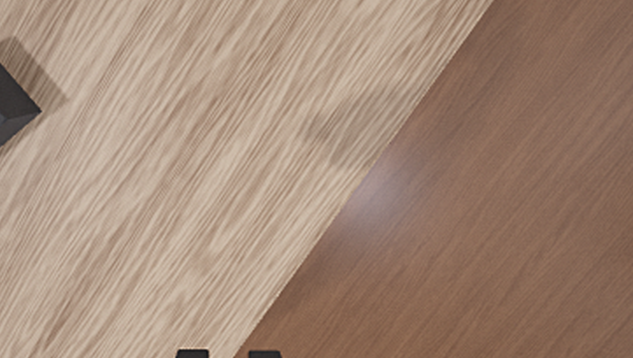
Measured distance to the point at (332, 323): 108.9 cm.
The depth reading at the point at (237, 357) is 107.3 cm.
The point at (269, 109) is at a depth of 30.5 cm.
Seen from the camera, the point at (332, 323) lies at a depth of 108.9 cm.
